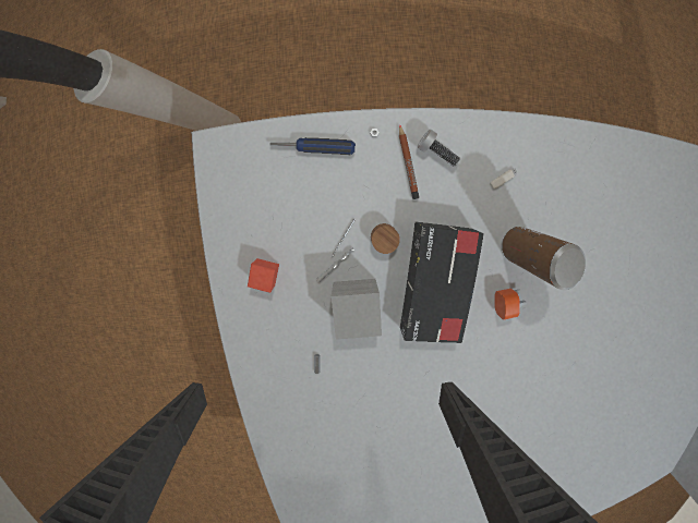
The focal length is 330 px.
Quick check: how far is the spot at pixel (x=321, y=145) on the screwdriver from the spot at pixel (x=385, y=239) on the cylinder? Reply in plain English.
I'd say 14.1 cm.
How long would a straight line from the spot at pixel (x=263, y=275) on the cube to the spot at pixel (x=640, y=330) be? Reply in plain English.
About 71.4 cm, straight-line.
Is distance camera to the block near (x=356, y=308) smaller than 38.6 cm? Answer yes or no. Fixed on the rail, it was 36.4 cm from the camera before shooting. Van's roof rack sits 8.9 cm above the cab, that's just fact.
yes
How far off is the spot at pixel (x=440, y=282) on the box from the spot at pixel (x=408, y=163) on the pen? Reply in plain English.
14.2 cm
